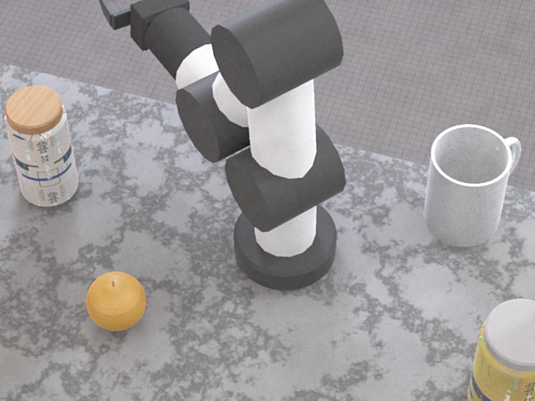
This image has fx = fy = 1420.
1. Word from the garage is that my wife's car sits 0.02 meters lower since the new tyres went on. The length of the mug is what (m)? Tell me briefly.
Roughly 0.14 meters at its longest.
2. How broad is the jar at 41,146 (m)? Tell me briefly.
It measures about 0.07 meters.
